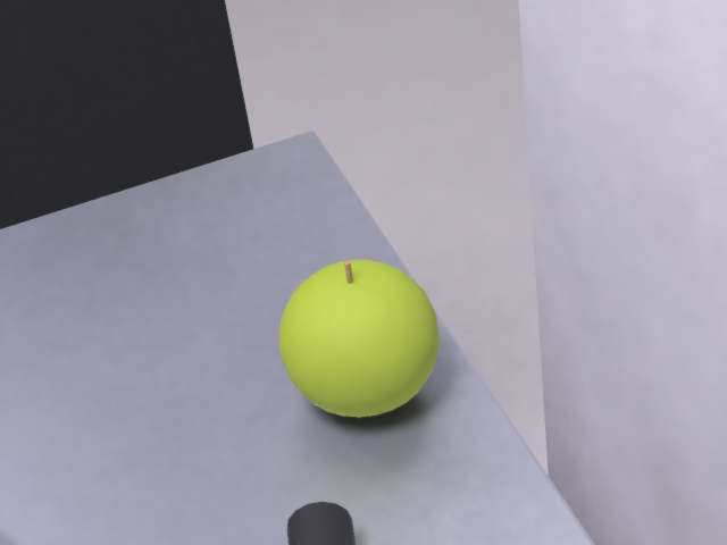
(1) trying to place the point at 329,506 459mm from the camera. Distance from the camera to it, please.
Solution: Around 596mm.
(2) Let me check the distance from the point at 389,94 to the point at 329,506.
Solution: Around 1793mm.
